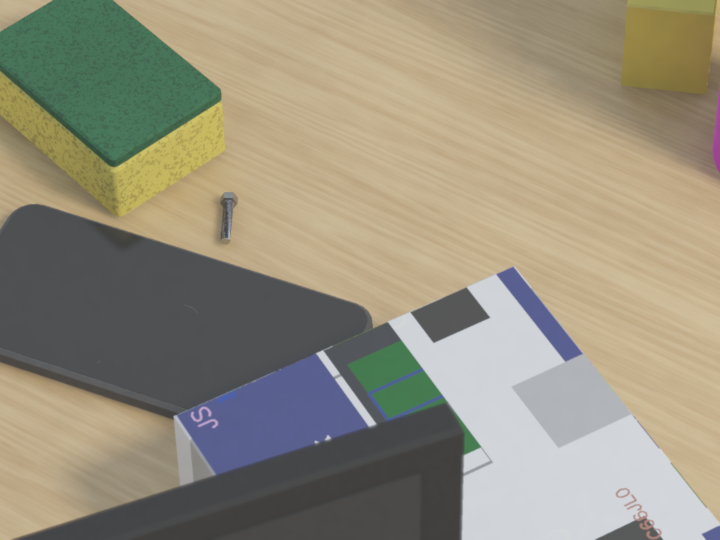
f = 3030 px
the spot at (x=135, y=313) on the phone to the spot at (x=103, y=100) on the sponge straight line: 9 centimeters
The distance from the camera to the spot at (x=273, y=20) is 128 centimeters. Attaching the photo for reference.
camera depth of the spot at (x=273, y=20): 128 centimeters
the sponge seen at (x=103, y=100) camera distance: 120 centimeters
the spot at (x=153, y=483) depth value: 112 centimeters
